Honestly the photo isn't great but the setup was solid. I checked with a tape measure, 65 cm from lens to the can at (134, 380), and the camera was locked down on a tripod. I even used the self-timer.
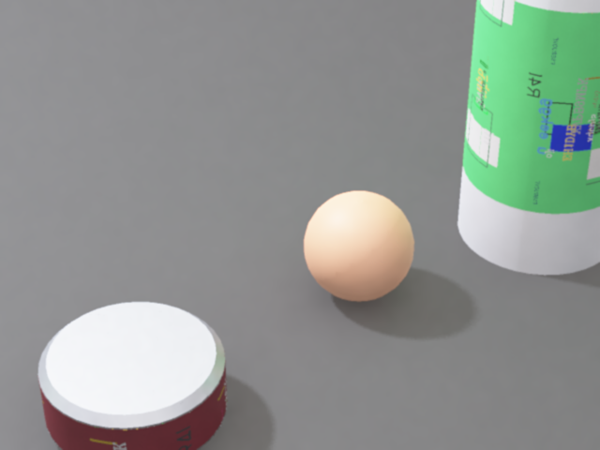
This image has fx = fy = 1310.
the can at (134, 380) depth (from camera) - 65 cm
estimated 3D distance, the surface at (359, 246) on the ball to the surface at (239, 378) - 9.8 cm
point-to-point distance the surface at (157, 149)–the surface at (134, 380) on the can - 27.8 cm
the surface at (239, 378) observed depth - 70.9 cm
